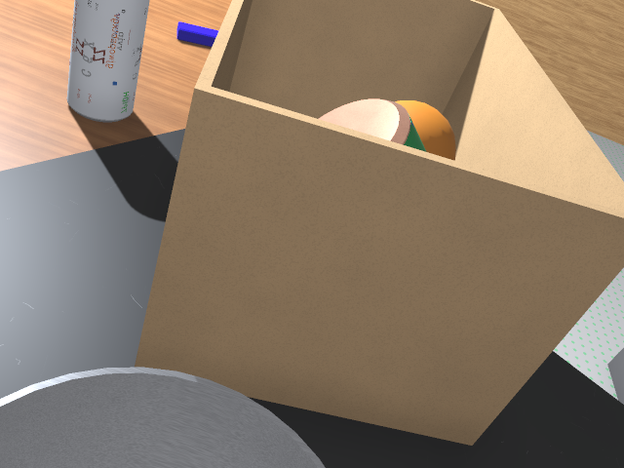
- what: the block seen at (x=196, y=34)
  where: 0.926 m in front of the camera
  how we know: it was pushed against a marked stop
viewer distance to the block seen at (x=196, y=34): 0.926 m
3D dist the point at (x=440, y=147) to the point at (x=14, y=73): 0.516 m
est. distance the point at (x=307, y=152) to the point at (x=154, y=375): 0.156 m
